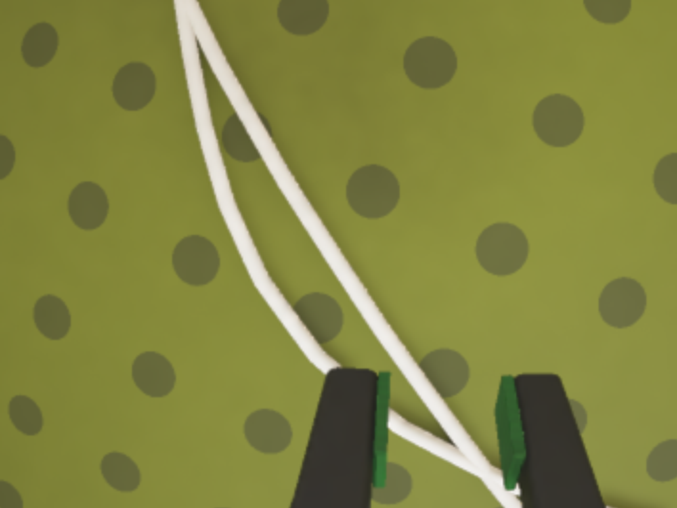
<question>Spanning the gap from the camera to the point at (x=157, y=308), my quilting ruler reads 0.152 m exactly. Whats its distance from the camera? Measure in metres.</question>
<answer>0.152 m</answer>
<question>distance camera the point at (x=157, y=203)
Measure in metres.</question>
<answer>0.149 m</answer>
